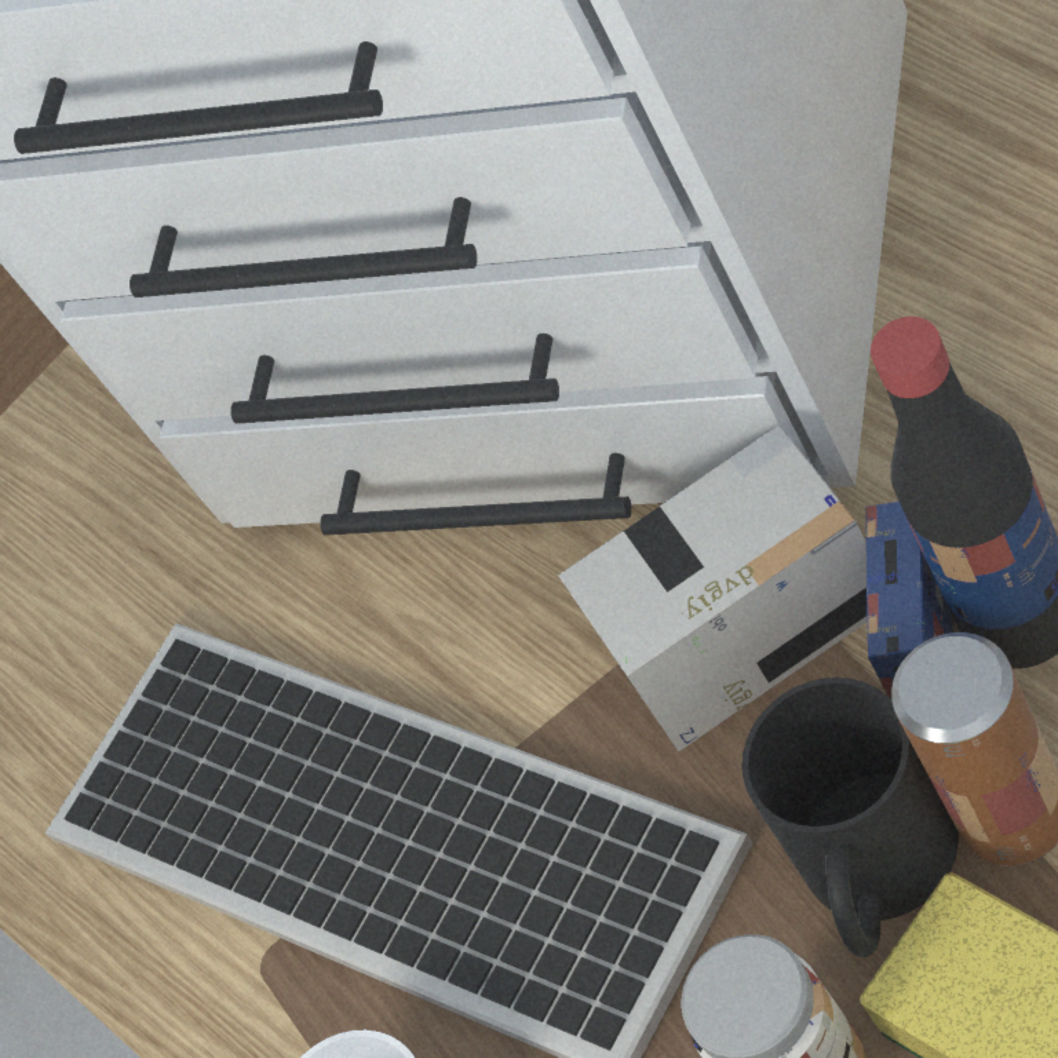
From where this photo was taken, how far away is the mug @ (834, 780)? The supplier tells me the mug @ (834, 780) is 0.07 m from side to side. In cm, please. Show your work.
Physical size ≈ 7.0 cm, as given
Opposite edges: (786, 851), (921, 763)
Size in the image = sqrt((921 - 786)^2 + (851 - 763)^2) = 161 px
Focal length ≈ 2870 px
Distance = focal length * physical size / size in the image = 2870 * 7.0 / 161 = 124.8 cm
